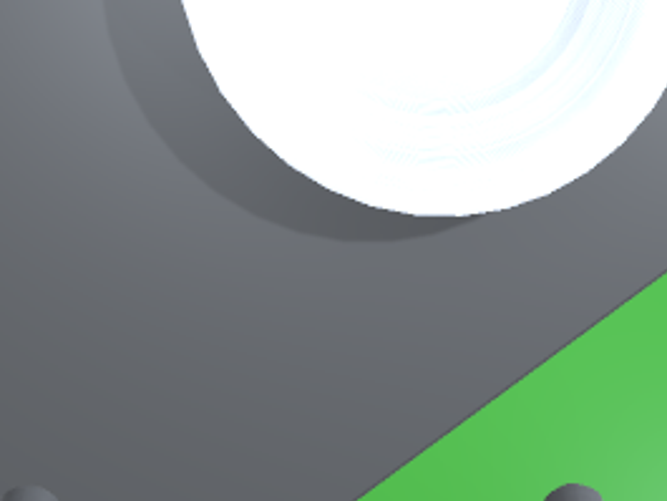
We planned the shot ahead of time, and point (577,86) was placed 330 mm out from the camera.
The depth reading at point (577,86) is 330 mm.
